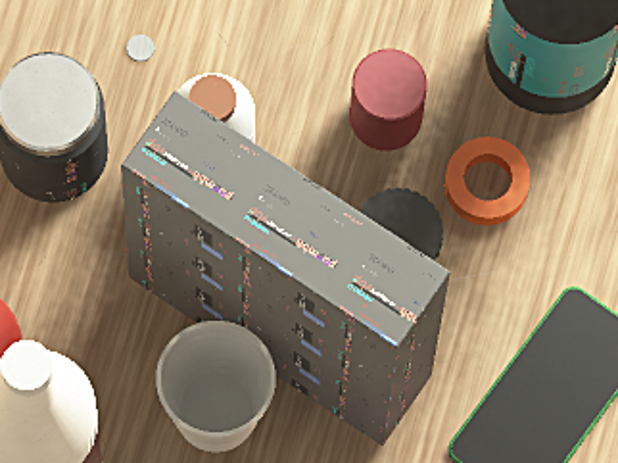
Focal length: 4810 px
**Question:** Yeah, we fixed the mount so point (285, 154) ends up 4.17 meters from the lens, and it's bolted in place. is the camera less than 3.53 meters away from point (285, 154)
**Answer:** Nope

